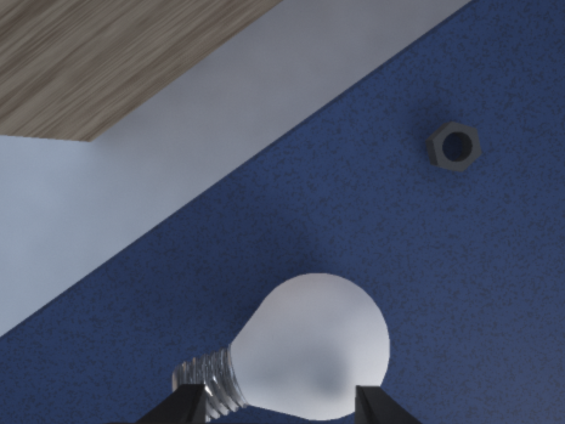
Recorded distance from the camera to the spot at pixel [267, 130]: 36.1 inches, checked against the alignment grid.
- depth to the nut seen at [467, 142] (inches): 8.4
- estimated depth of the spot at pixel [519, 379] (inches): 9.3
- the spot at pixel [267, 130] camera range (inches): 36.1
